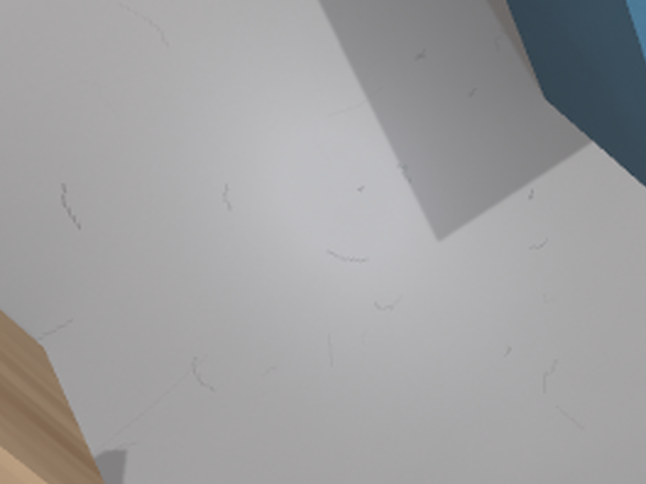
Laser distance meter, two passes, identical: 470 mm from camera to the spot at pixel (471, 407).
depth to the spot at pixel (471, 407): 470 mm.
